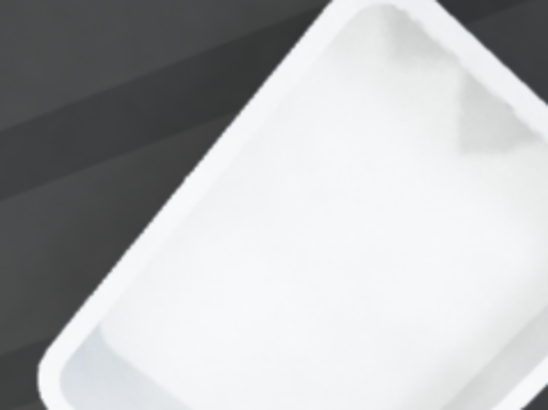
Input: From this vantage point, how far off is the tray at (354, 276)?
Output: roughly 23.4 centimeters
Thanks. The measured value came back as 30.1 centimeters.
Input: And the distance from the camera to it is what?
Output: 30.1 centimeters
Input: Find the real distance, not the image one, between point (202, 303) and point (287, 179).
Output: roughly 5.6 centimeters
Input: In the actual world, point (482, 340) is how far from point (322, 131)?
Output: roughly 9.7 centimeters
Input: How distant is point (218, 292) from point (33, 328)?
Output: roughly 7.3 centimeters
